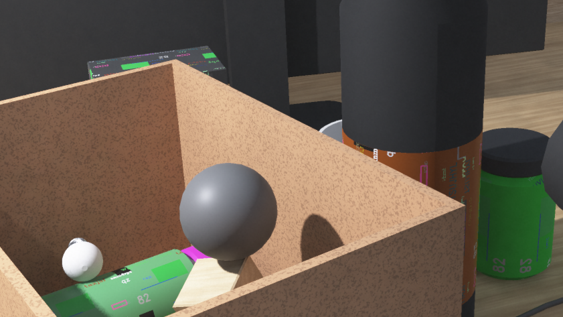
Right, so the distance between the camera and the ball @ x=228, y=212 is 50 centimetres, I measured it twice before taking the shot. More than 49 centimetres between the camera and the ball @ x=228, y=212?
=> yep
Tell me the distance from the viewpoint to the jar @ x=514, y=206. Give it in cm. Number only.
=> 66.8
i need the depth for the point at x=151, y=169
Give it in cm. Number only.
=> 69.6
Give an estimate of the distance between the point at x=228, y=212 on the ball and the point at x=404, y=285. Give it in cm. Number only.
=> 11.2
